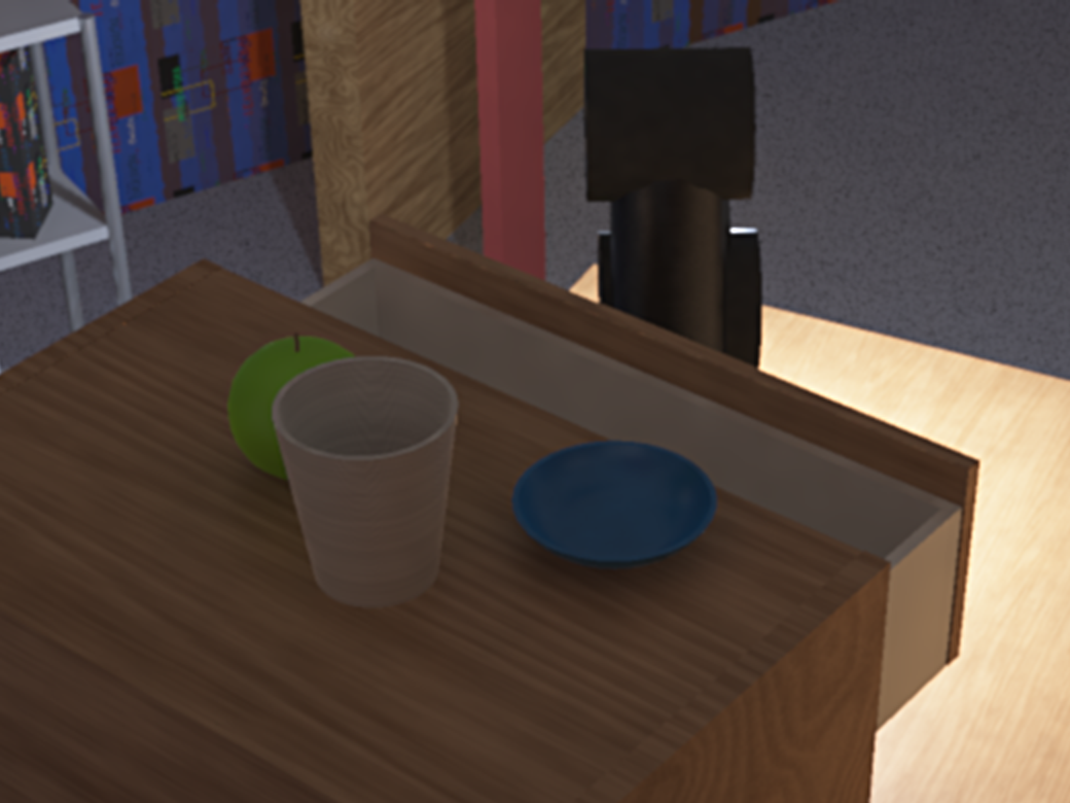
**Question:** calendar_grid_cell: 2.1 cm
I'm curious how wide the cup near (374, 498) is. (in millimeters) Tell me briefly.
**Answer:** The physical width of the cup near (374, 498) comes out to 76mm.

